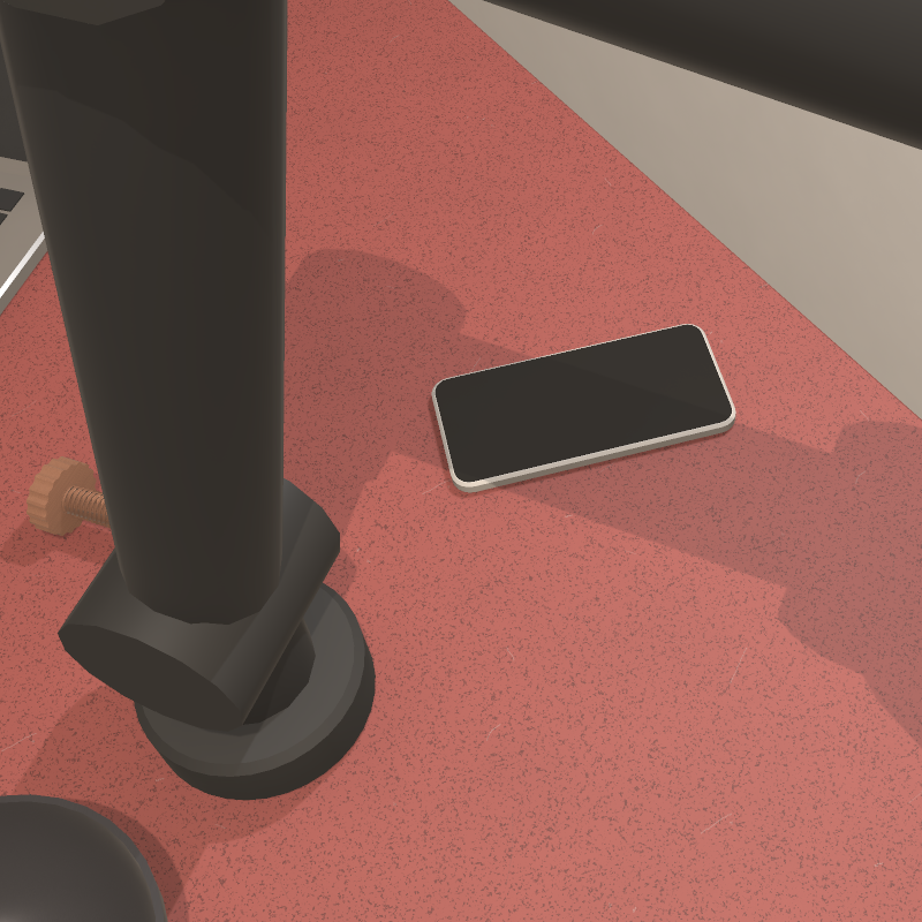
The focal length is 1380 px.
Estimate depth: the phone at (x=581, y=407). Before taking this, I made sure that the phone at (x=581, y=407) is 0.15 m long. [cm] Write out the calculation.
True size = 15.0 cm (your figure)
Edge pixels: (443, 439), (721, 372)
Apparent size = sqrt((721 - 443)^2 + (439 - 372)^2) = 286 px
Depth = focal length * true size / apparent size = 1380 * 15.0 / 286 = 72.4 cm
